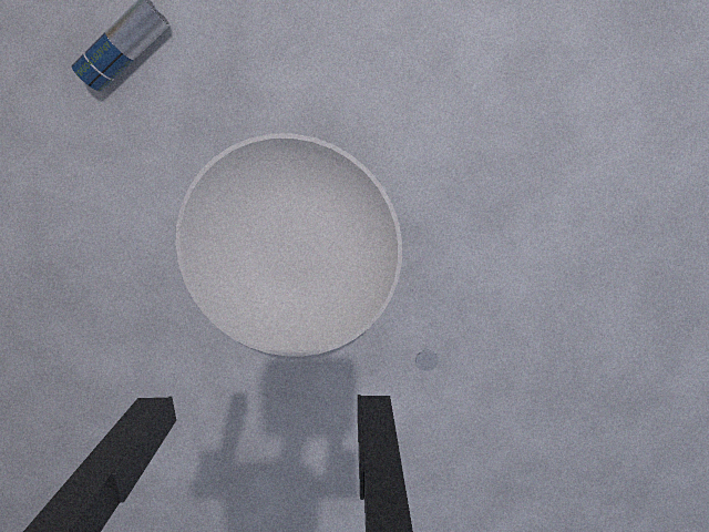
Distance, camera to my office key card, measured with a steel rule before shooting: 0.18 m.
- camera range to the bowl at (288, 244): 0.284 m
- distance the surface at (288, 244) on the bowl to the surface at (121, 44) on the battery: 0.173 m
